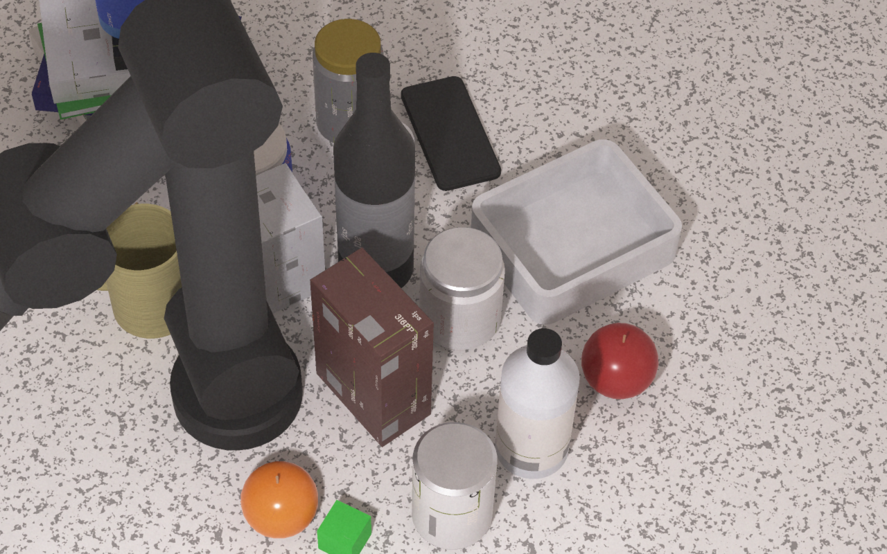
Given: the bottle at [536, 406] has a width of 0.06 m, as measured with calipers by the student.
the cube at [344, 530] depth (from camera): 1.41 m
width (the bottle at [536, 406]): 0.06 m
